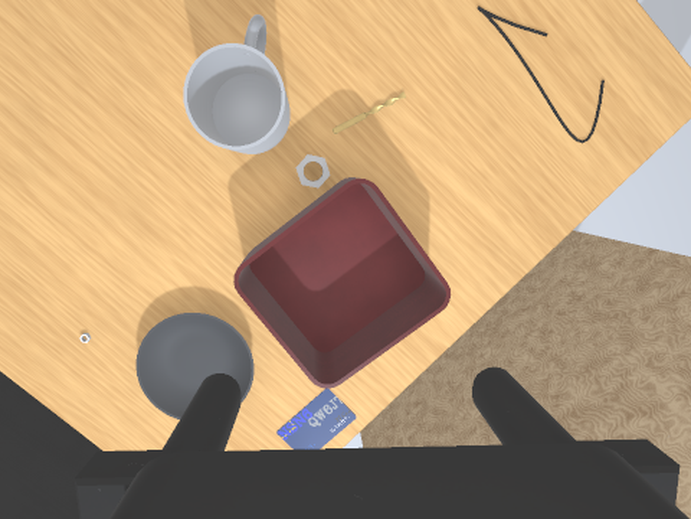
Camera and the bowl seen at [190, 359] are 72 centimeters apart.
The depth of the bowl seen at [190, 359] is 72 centimeters.
